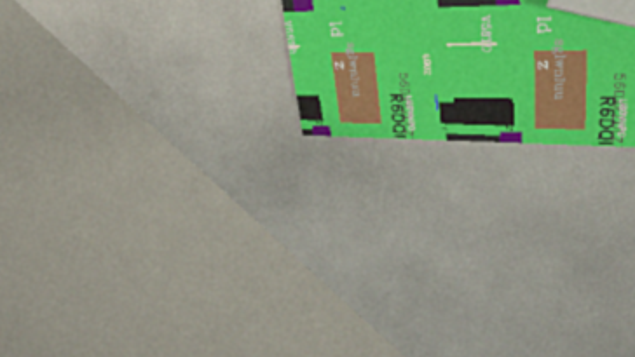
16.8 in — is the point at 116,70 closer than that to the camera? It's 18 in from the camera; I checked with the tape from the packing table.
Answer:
no
